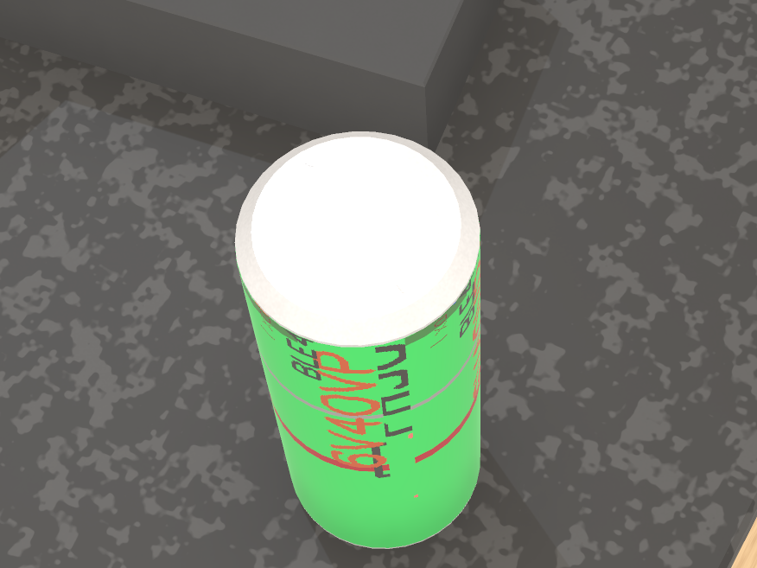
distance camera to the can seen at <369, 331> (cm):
37
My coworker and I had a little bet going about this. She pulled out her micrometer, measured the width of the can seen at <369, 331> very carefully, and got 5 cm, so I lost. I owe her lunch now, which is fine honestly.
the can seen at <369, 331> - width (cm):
5
